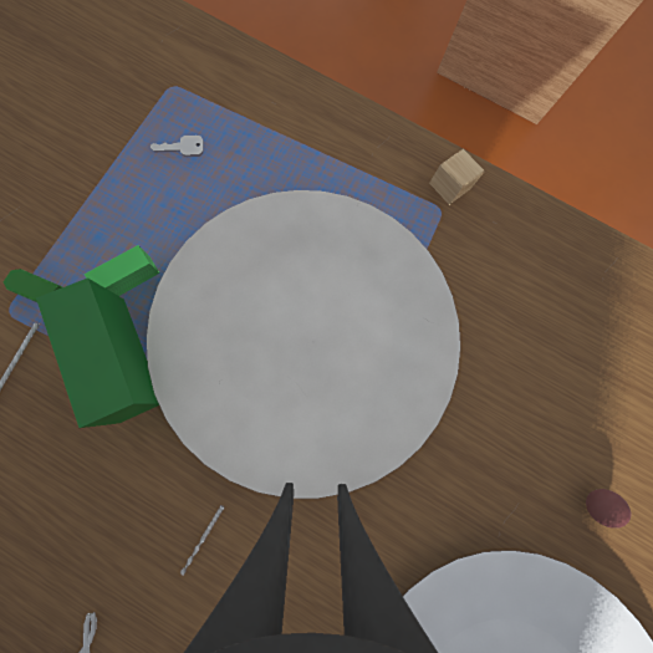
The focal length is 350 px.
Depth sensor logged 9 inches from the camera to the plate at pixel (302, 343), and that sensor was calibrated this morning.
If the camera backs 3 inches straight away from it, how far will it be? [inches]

That would be 12 inches.

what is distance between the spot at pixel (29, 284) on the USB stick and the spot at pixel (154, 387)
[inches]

4 inches

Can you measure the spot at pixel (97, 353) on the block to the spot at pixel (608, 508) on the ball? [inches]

It comes to 12 inches.

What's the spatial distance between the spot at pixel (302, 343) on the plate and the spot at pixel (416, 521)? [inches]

I get 5 inches.

